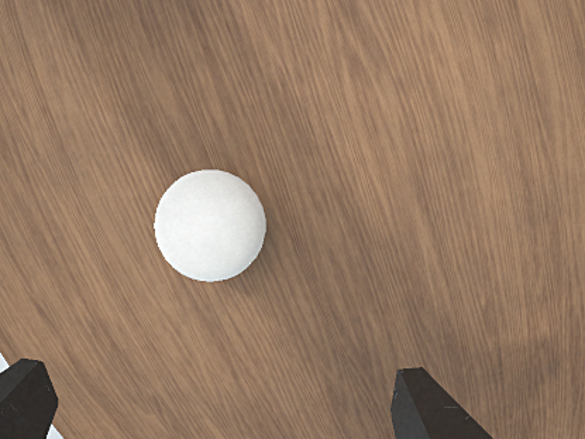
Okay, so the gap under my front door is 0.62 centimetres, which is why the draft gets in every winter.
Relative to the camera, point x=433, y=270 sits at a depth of 26 centimetres.
